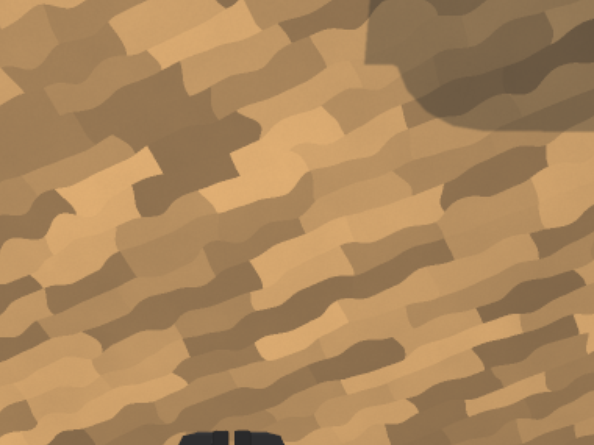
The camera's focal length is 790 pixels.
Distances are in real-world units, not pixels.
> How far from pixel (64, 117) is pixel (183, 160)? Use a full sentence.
The straight-line distance between pixel (183, 160) and pixel (64, 117) is 3.8 cm.
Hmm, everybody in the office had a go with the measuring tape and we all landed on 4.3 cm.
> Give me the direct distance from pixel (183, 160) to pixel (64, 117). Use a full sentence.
In the real scene, pixel (183, 160) and pixel (64, 117) are separated by 4.3 cm, point to point.
